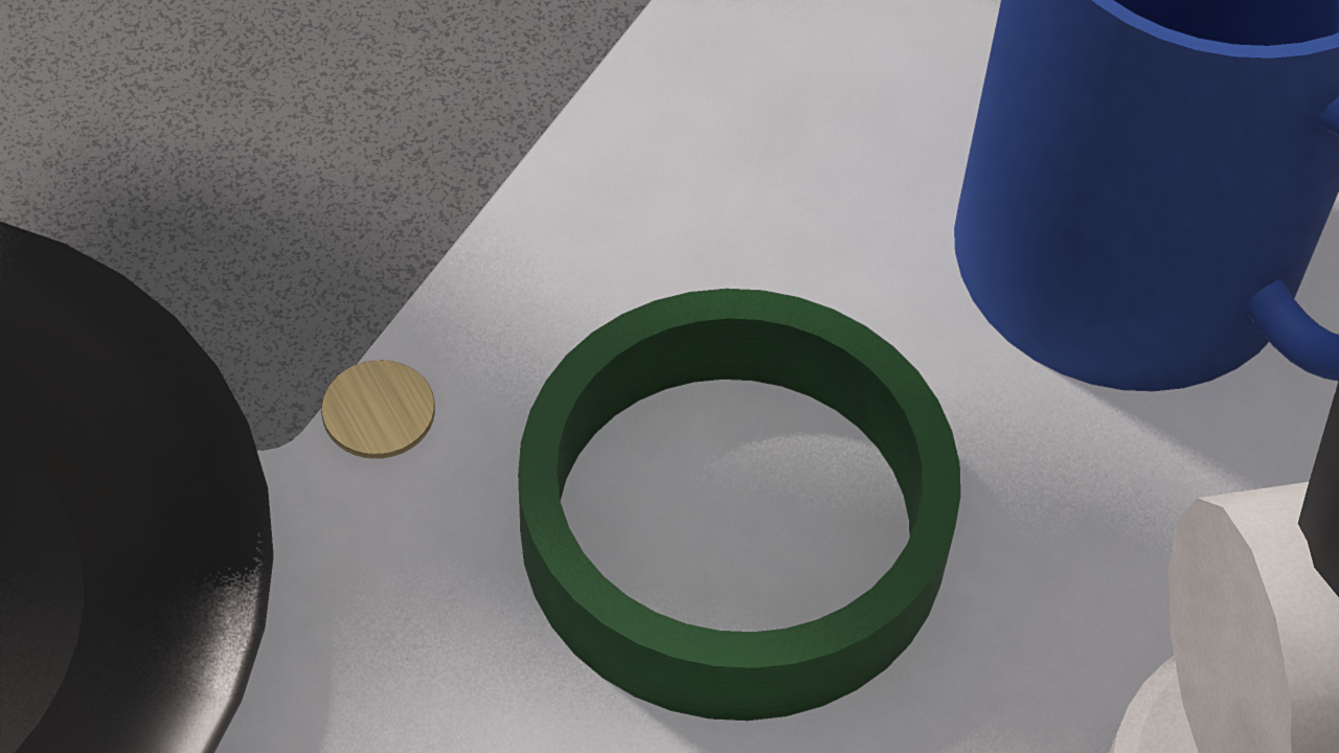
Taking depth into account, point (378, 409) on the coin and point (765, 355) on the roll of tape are 8.6 cm apart.
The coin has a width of 2.5 cm.
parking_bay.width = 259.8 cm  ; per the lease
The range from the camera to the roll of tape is 54.9 cm.
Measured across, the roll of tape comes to 9 cm.
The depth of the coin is 54.8 cm.
